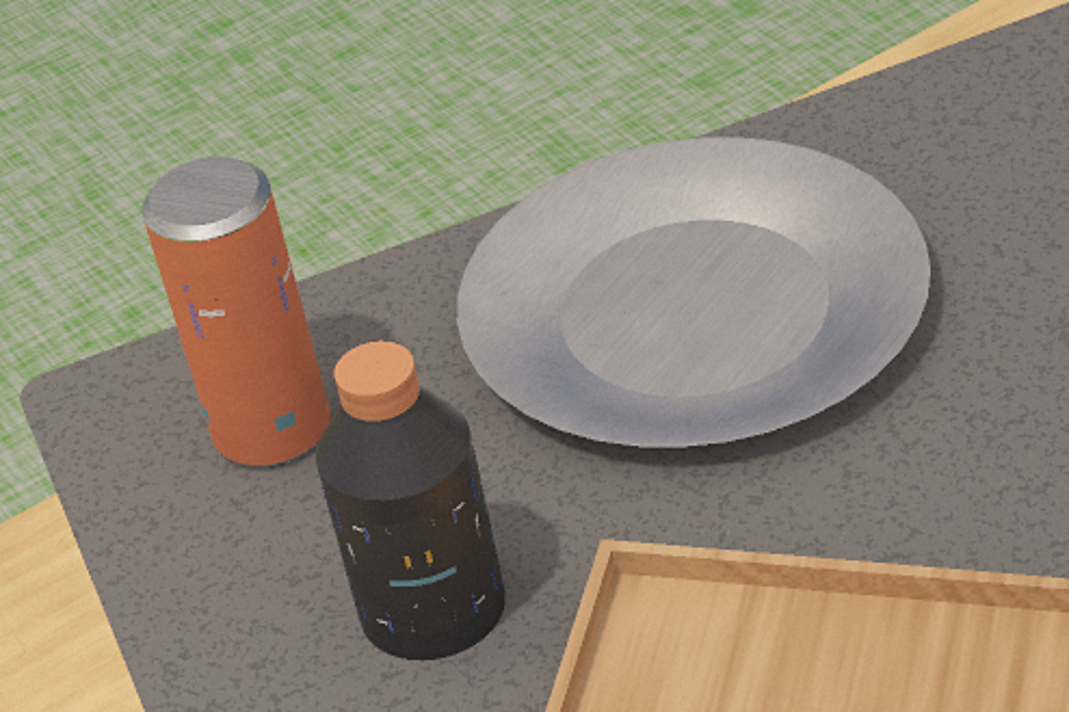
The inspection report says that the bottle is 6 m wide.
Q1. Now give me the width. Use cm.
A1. About 6 cm, going by the photo. Is 6 m a typo?

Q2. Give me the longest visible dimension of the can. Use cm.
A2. 14 cm end to end.

